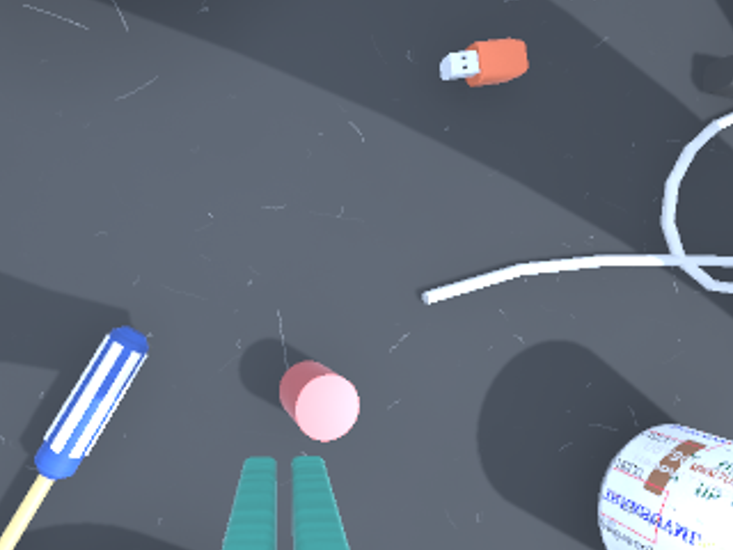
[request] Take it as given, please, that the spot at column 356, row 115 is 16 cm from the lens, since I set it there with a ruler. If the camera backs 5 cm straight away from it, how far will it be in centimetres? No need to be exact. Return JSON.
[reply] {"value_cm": 21}
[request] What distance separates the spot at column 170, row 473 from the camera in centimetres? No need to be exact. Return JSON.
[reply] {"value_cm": 13}
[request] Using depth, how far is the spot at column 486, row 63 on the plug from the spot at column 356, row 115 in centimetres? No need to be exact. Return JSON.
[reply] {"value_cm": 5}
